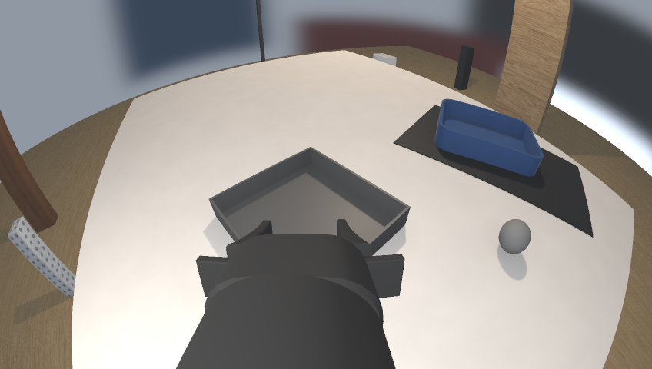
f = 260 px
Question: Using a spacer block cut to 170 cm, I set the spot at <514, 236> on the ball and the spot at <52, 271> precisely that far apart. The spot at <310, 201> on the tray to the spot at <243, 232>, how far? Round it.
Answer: around 10 cm

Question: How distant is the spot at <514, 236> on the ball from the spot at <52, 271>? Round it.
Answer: 170 cm

